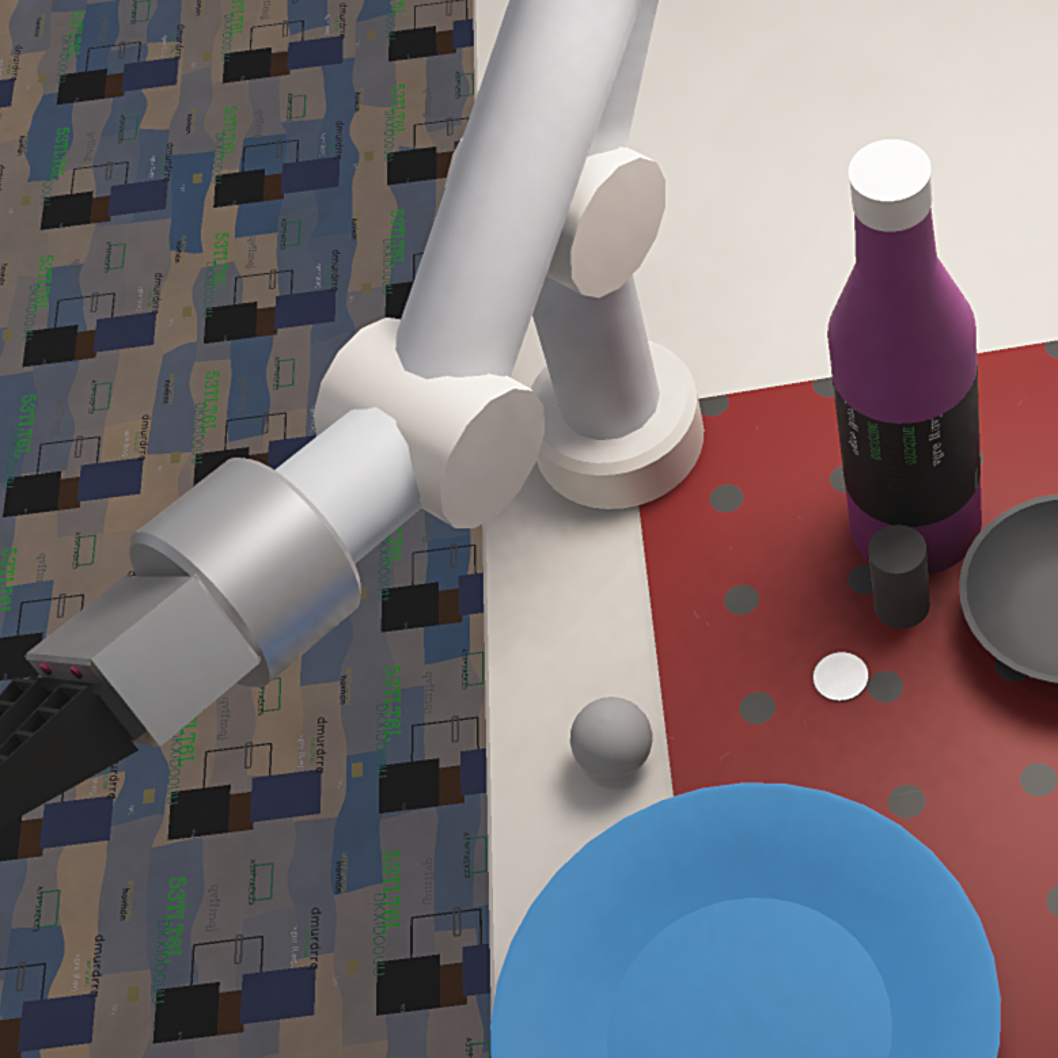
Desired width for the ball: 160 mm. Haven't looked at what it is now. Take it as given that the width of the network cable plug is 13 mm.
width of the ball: 33 mm.
